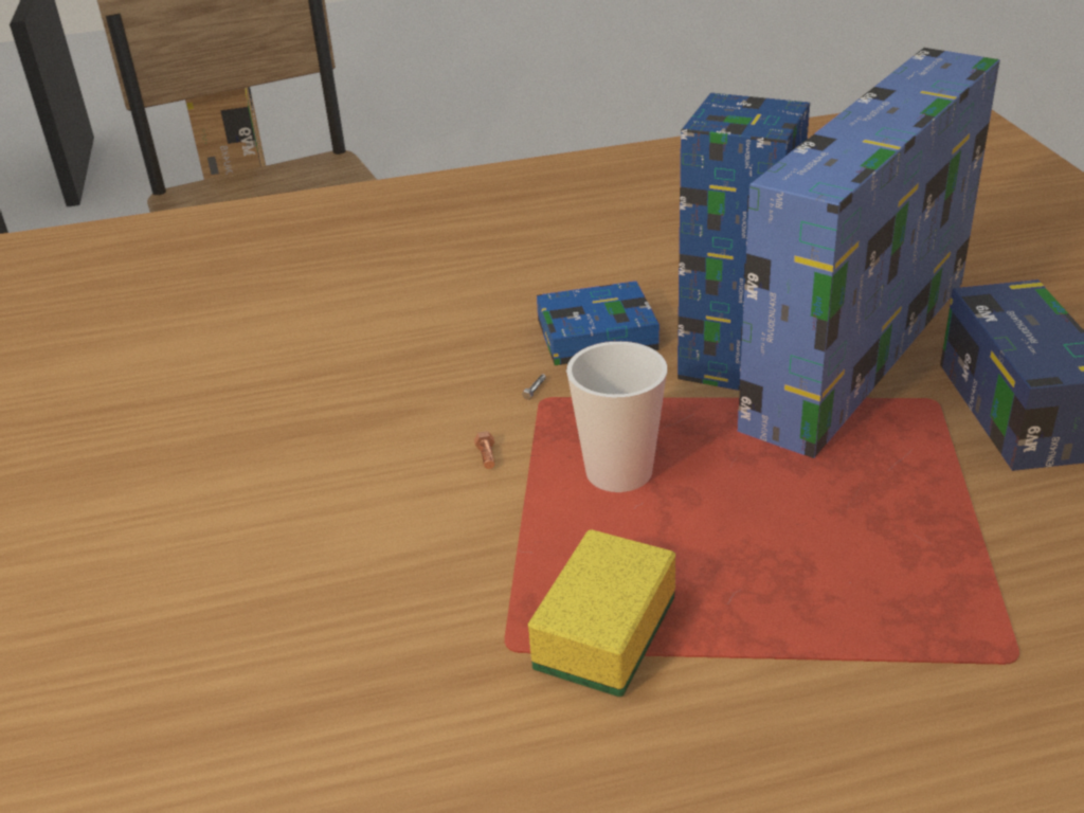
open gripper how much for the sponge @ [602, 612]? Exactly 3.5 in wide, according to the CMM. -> 3.5 in
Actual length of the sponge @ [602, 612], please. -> Roughly 4.9 in
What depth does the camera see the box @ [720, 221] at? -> Roughly 44.6 in
